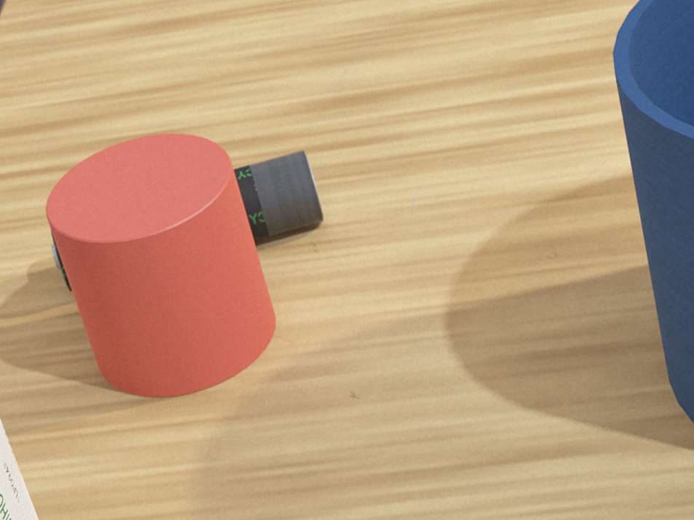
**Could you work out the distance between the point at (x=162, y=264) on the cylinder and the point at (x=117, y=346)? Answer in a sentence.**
The 3D distance between the point at (x=162, y=264) on the cylinder and the point at (x=117, y=346) comes to 2.7 centimetres.

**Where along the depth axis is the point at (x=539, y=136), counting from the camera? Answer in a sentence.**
The distance between the lens and the point at (x=539, y=136) is 59.5 centimetres.

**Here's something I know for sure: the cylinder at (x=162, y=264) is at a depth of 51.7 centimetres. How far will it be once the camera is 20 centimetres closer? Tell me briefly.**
Going by the figure you gave, it's 31.7 centimetres.

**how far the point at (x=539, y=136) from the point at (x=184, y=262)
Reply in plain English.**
Straight-line distance, the point at (x=539, y=136) to the point at (x=184, y=262): 11.8 centimetres.

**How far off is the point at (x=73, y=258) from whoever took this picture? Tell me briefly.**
The point at (x=73, y=258) sits 52.3 centimetres from the camera.

